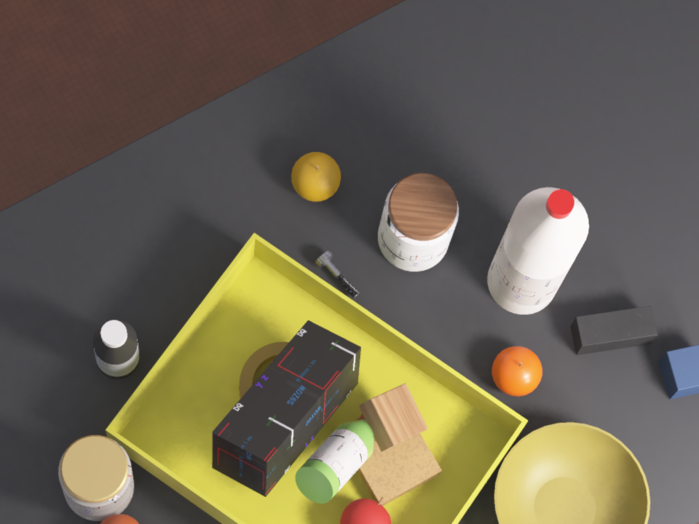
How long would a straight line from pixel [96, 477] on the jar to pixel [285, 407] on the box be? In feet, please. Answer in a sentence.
From pixel [96, 477] on the jar to pixel [285, 407] on the box it is 0.8 feet.

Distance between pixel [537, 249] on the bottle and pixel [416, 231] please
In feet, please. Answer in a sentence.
The straight-line distance between pixel [537, 249] on the bottle and pixel [416, 231] is 0.6 feet.

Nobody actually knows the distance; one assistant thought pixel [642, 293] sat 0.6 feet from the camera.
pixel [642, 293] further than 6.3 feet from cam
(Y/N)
Y

